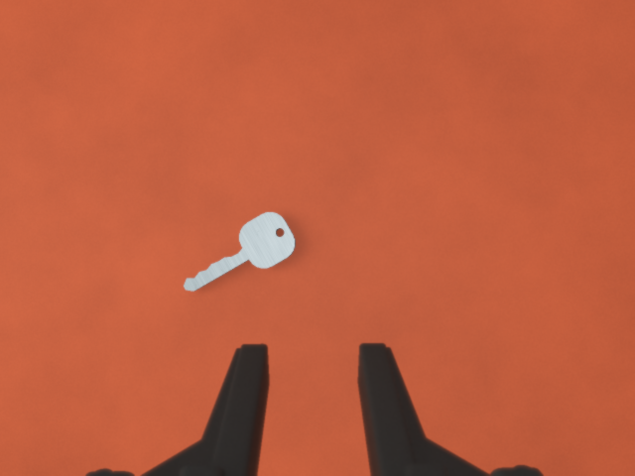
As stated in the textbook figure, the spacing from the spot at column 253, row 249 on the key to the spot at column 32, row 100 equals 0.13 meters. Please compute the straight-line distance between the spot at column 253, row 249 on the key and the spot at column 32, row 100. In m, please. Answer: 0.13 meters
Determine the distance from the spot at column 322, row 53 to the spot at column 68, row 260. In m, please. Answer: 0.153 meters
